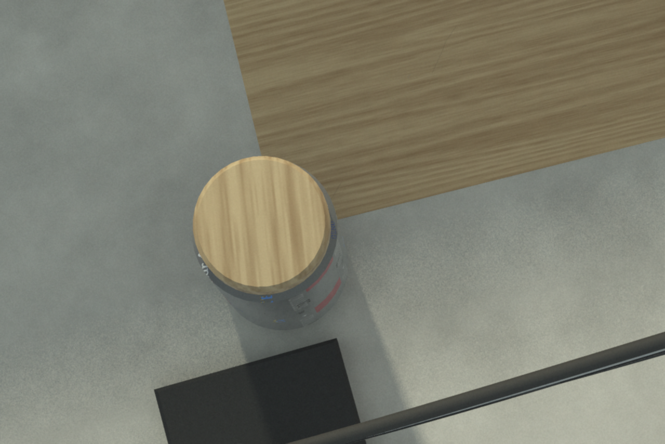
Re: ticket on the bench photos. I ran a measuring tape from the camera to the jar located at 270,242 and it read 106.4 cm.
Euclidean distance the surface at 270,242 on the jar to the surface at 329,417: 17.1 cm
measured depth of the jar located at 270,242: 106.4 cm
